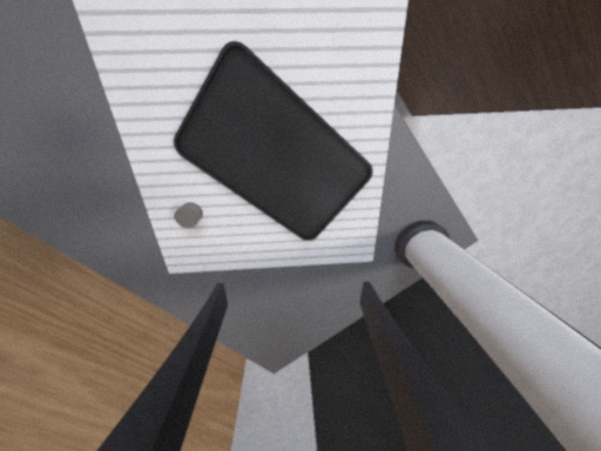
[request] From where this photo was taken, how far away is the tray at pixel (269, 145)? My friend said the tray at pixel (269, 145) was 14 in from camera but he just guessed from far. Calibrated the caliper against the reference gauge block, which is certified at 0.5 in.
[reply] 12.2 in.
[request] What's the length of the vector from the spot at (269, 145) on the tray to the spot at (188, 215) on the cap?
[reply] 6.2 in.
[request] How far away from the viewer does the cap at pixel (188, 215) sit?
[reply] 12.8 in.
